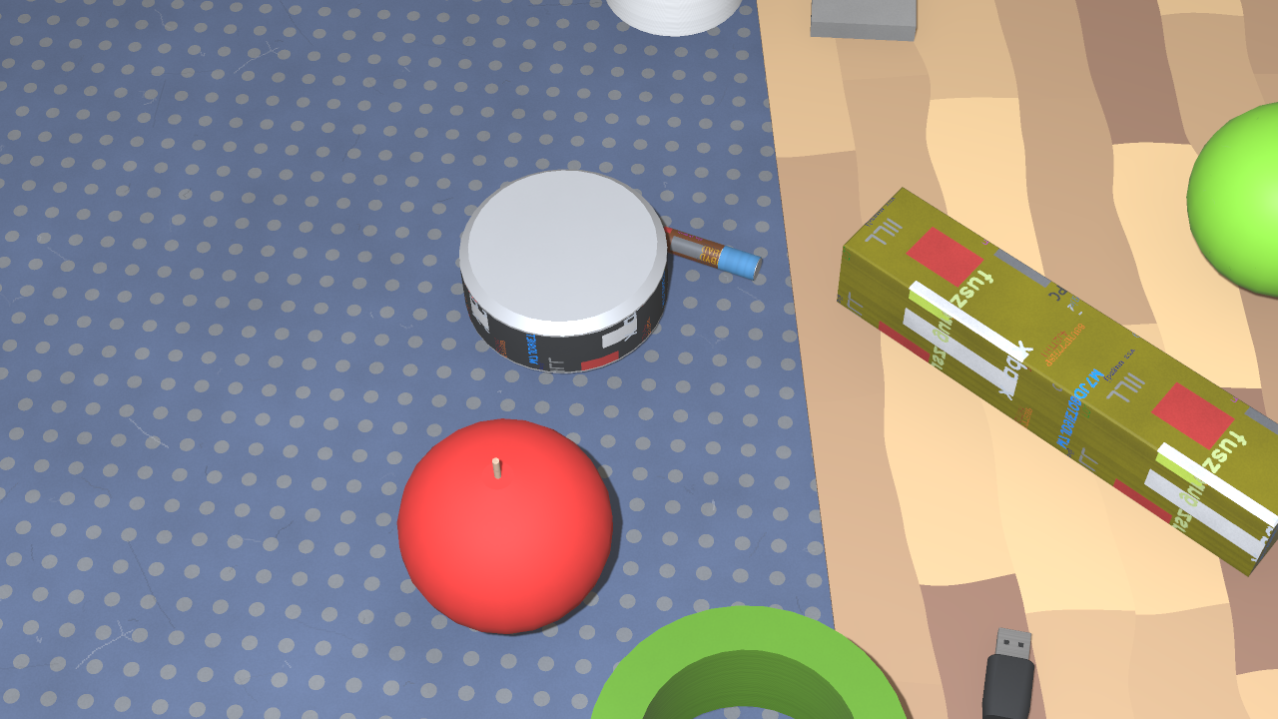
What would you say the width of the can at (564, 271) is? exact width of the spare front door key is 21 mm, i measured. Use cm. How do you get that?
Distance from the camera: about 78.7 cm
Edge pixels: (460, 271), (667, 271)
Apparent size = 667 - 460 = 207 px
Focal length: about 1950 px
Real size = distance from the camera * apparent size / focal length = 78.7 * 207 / 1950 = 8.4 cm
